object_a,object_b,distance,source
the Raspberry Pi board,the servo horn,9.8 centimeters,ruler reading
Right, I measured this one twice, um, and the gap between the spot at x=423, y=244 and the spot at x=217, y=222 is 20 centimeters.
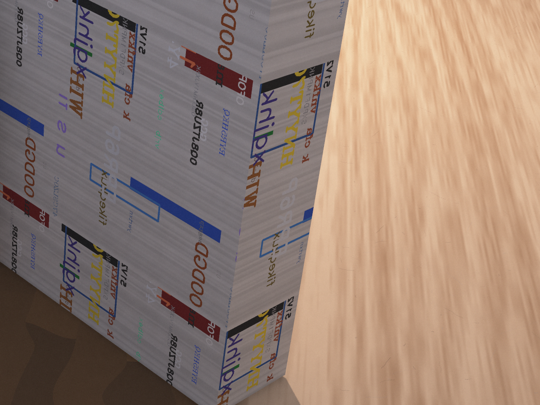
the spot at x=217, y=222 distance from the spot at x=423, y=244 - 20 centimeters.
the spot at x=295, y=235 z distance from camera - 44 centimeters.
